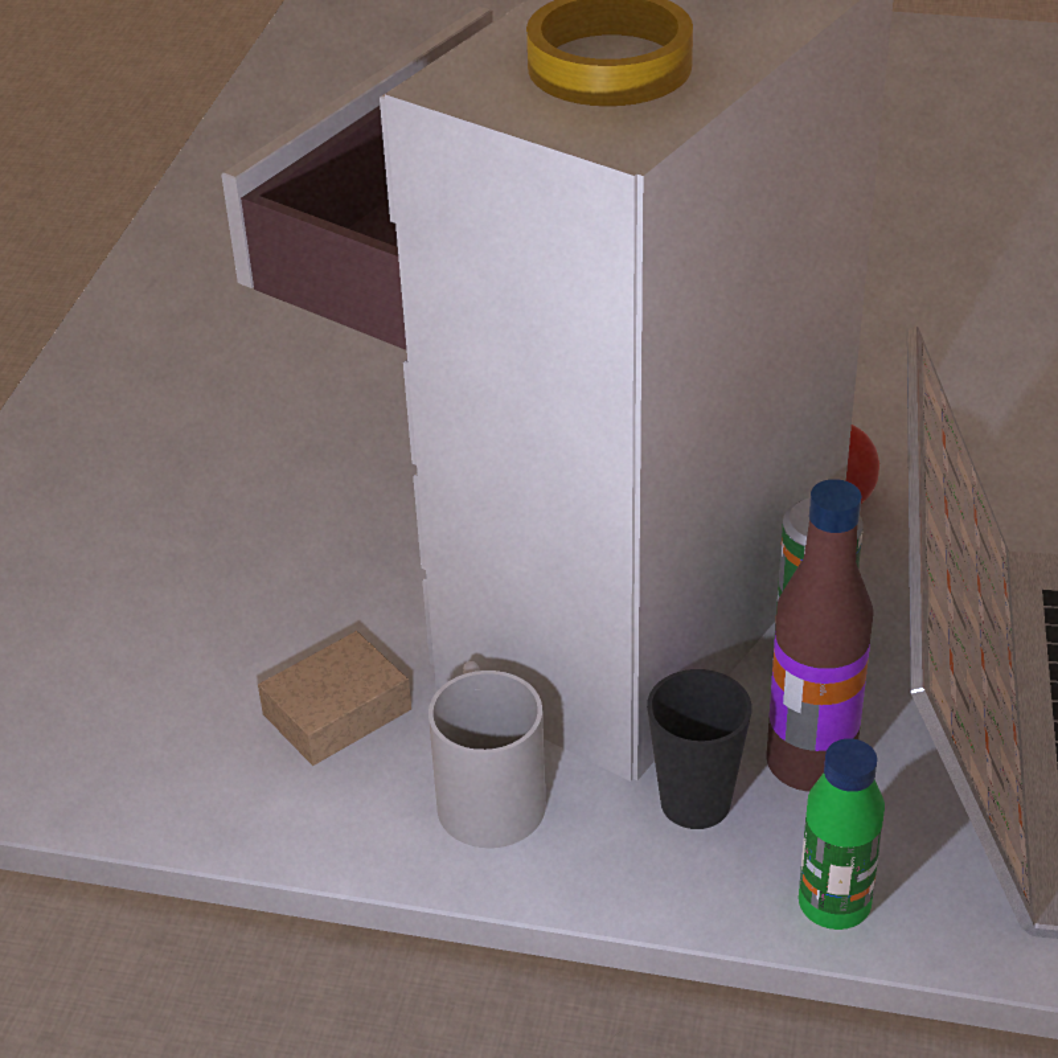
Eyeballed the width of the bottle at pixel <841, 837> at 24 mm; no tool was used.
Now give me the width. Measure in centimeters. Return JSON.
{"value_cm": 4.4}
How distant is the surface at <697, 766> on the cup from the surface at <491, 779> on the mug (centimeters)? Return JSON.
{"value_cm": 12.9}
